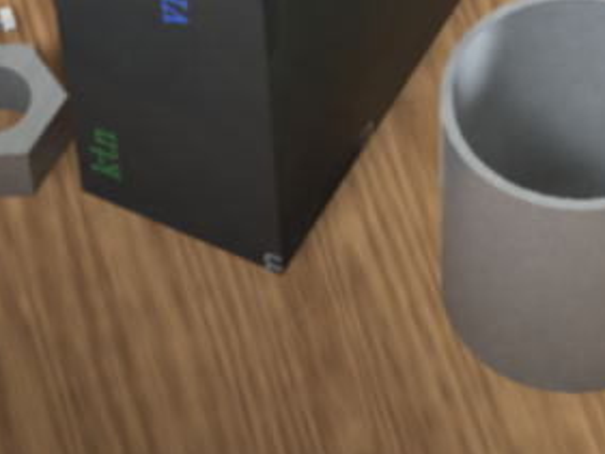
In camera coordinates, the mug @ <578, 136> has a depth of 100 cm.
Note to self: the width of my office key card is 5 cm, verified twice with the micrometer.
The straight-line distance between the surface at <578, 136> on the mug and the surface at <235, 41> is 12 cm.
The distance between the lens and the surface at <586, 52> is 97 cm.
